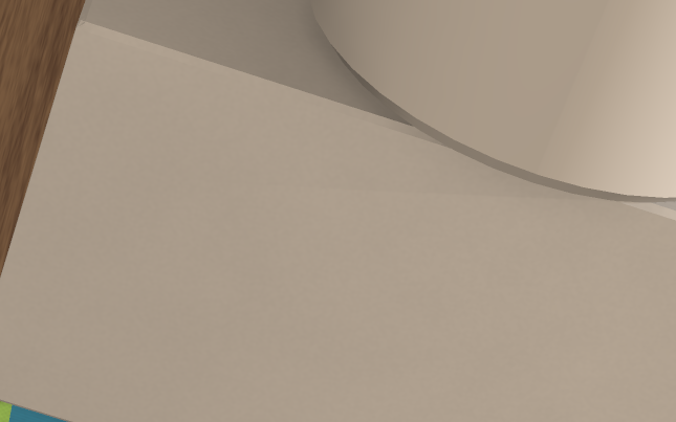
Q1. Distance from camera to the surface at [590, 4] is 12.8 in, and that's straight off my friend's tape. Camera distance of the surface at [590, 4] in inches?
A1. 12.8 in

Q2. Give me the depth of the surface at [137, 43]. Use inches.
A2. roughly 13.4 in

